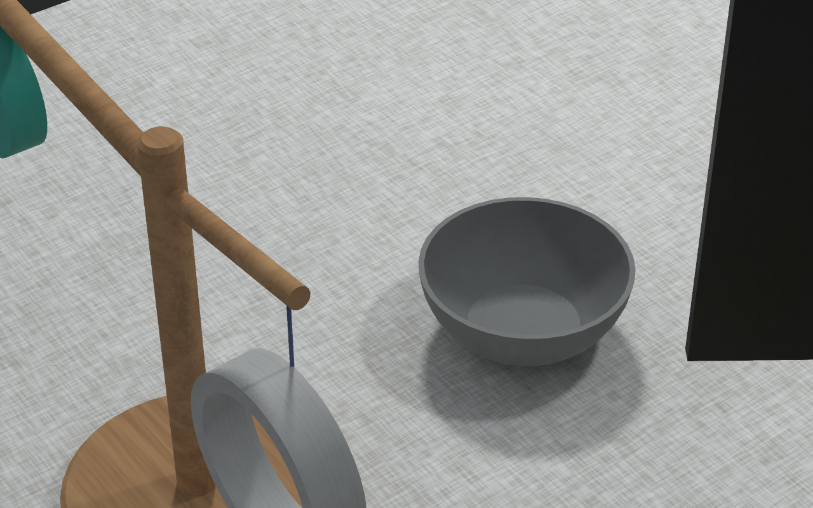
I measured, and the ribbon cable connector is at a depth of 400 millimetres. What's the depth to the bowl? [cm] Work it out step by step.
Physical size ~ 11.1 cm
Endpoints: (420, 281), (634, 281)
Apparent size = 634 - 420 = 214 px
Focal length ~ 1900 px
Depth = focal length * physical size / apparent size = 1900 * 11.1 / 214 = 98.6 cm
